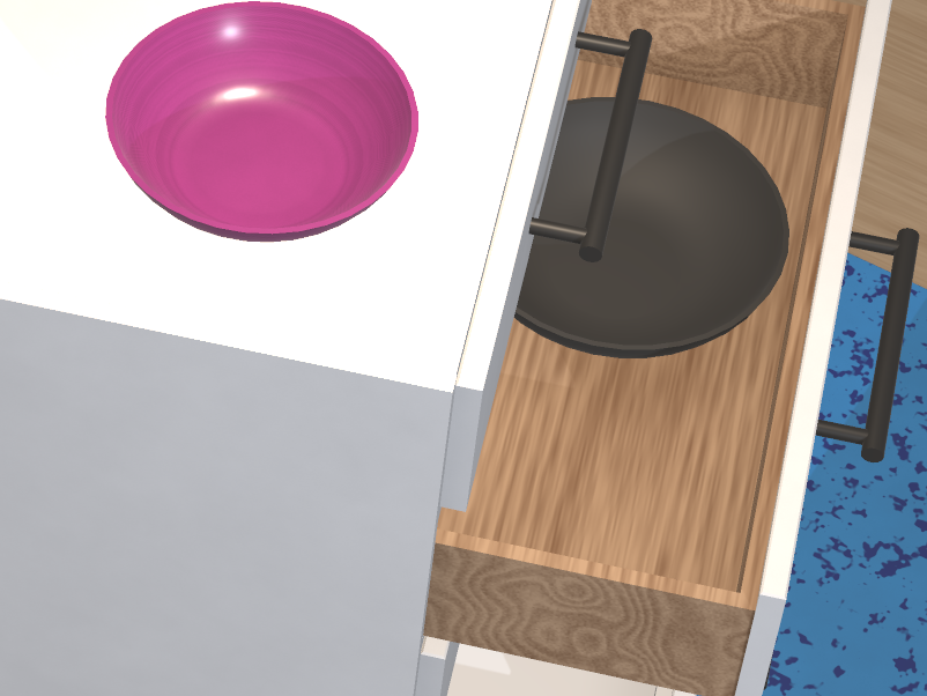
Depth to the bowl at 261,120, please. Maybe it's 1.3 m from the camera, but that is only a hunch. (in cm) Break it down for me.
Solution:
Physical size ≈ 13.7 cm
Endpoints: (106, 121), (417, 121)
Size in pixels = 417 - 106 = 311 px
Focal length ≈ 3850 px
Depth = focal length · physical size / size in pixels = 3850 · 13.7 / 311 = 169.6 cm
